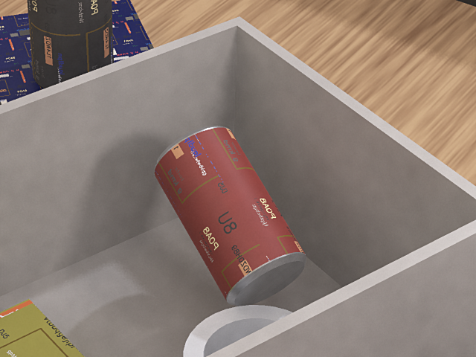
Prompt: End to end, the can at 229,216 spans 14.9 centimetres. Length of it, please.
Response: You said it's 14.9 centimetres.

